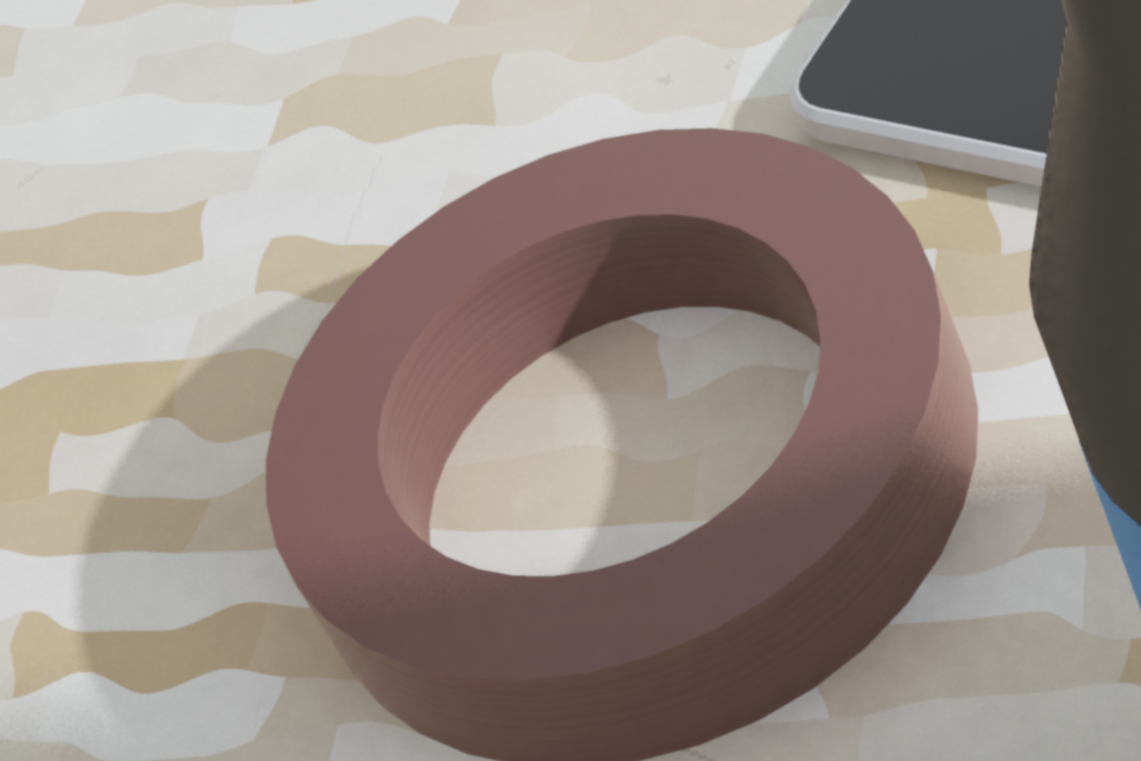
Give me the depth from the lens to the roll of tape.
Depth: 0.561 m.

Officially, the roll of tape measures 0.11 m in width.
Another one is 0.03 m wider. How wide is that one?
It works out to 0.14 m.

